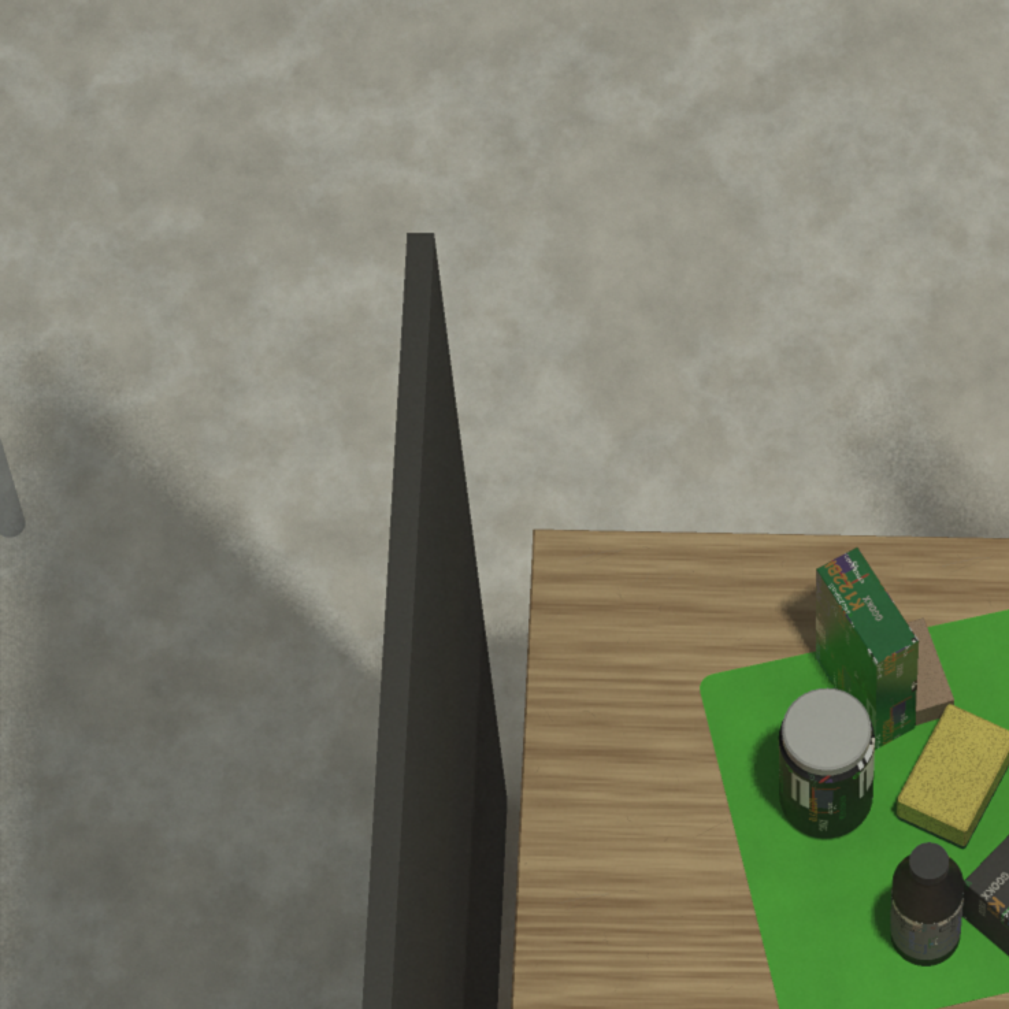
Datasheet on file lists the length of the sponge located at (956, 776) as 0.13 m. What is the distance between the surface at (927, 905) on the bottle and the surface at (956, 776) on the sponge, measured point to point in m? 0.21 m
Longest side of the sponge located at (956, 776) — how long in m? 0.13 m
